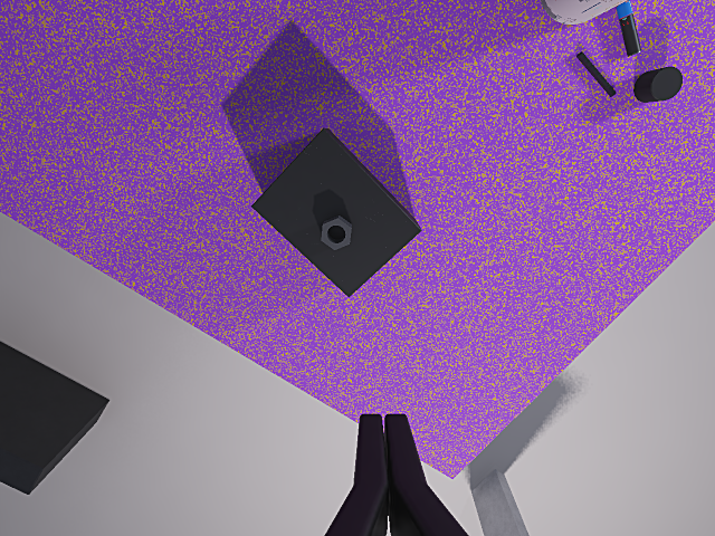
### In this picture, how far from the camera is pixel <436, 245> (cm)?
~42.5 cm.

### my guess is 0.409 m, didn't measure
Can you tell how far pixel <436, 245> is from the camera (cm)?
~42.5 cm.

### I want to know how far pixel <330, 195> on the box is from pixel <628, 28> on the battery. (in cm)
~29.8 cm.

